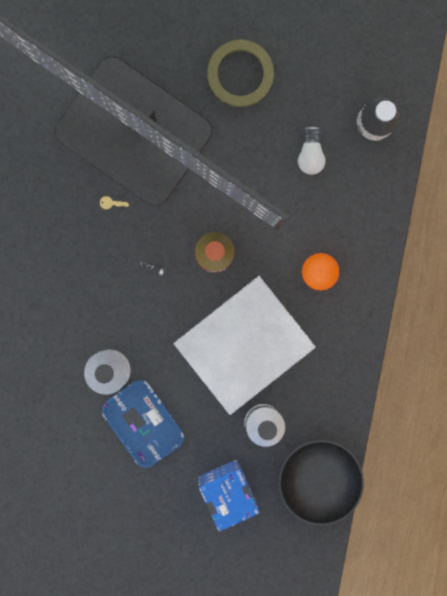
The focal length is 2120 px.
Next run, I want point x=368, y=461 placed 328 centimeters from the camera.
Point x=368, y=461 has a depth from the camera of 412 centimeters.
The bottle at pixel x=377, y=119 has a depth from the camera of 327 centimeters.
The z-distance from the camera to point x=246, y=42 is 345 centimeters.
